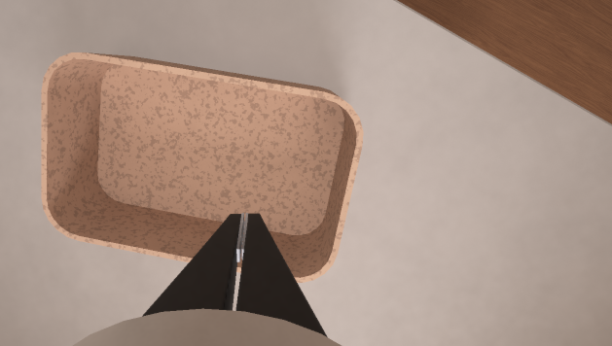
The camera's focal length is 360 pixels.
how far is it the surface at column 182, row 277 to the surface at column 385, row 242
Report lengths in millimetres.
Roughly 293 mm.
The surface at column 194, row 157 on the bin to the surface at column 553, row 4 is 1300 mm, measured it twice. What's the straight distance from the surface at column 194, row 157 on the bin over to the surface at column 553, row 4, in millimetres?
1300 mm.
